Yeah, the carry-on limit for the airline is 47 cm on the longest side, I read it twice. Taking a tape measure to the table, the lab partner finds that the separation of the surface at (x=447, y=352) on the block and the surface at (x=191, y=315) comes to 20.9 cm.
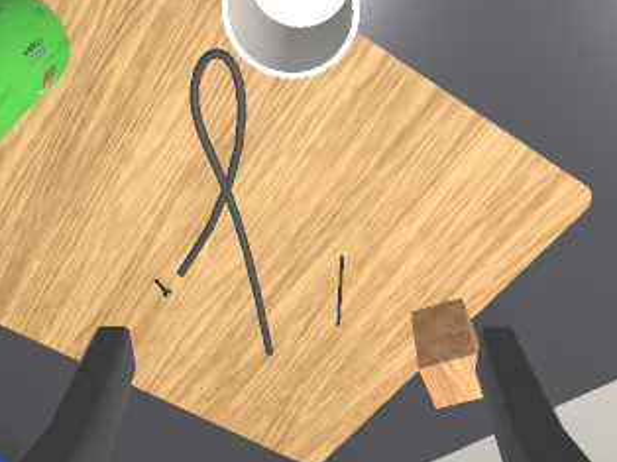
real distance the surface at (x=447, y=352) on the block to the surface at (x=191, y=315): 20.9 cm
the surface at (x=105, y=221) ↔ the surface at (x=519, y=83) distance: 31.4 cm
